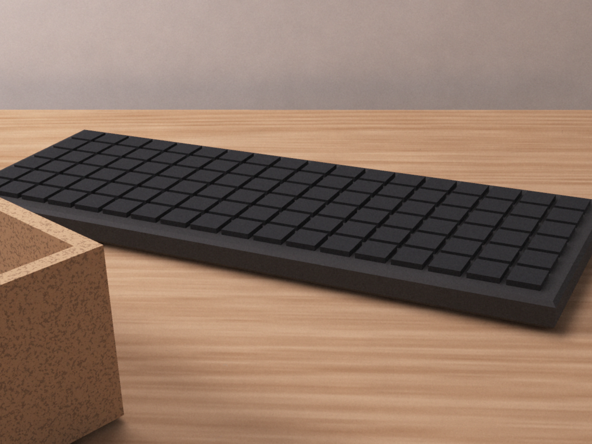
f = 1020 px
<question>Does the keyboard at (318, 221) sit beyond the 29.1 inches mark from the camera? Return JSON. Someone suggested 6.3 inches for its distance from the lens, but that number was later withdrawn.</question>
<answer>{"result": false}</answer>
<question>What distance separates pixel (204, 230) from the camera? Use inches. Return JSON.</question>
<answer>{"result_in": 21.2}</answer>
